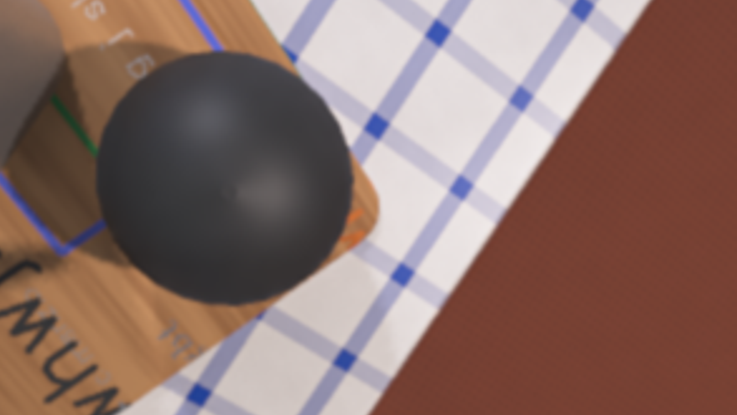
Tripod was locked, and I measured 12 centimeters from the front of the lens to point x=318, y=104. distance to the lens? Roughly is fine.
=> 12 centimeters
